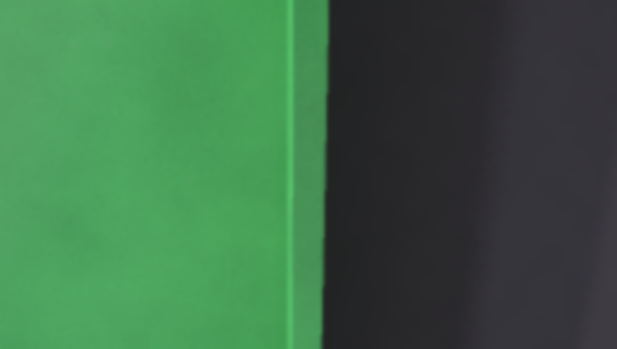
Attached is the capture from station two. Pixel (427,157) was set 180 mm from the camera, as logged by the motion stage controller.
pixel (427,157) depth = 180 mm.
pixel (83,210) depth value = 179 mm.
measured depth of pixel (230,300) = 191 mm.
